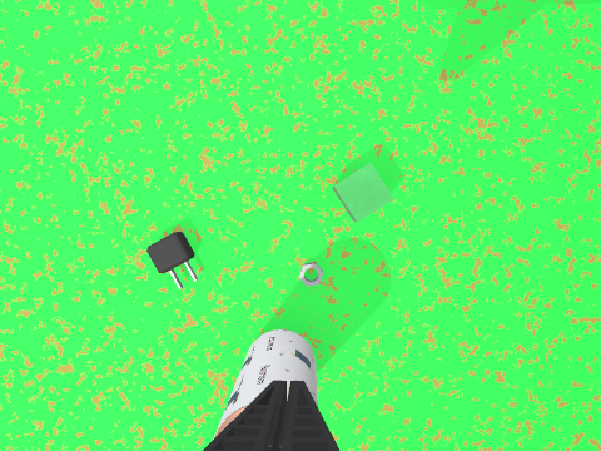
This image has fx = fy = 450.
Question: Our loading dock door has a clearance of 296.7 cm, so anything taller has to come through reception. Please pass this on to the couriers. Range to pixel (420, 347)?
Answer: Approximately 34.6 cm

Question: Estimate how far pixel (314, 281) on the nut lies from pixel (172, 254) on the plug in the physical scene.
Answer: Approximately 10.5 cm

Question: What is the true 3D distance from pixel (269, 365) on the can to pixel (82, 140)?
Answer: Approximately 21.9 cm

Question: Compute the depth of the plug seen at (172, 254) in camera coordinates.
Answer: Approximately 32.3 cm

